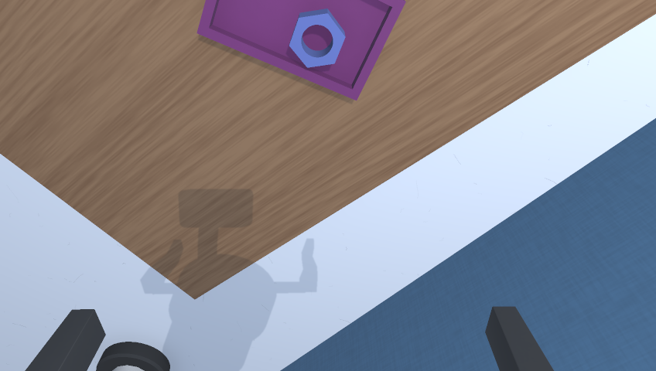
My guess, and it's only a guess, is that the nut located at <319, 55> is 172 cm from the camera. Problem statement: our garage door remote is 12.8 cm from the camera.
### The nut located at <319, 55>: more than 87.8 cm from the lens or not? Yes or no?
No.

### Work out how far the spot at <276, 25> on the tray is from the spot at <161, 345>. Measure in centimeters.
Roughly 43.9 cm in a straight line.

